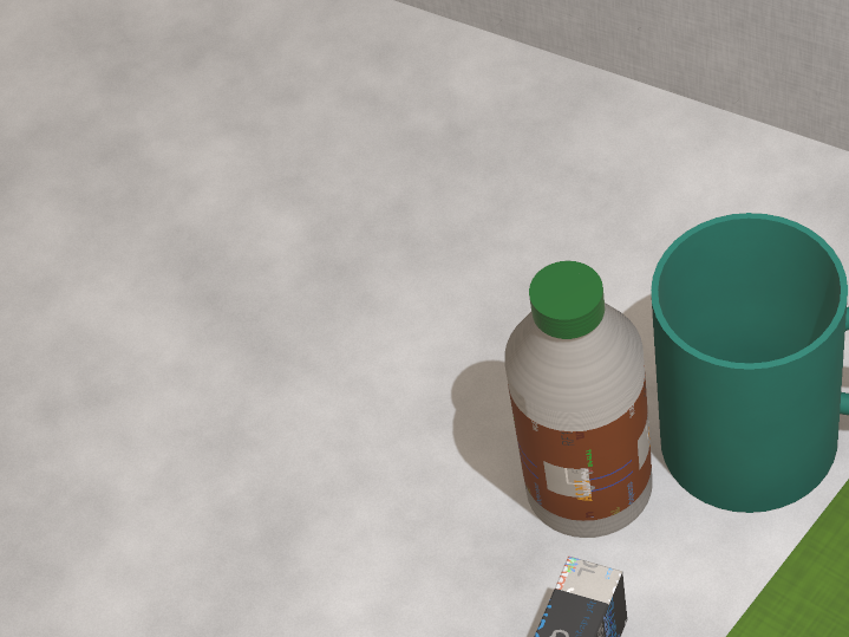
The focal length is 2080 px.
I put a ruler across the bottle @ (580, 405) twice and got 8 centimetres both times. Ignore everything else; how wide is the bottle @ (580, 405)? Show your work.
Real size = 8.0 cm (from the question)
There's nothing to calculate: the width is 8.0 cm.
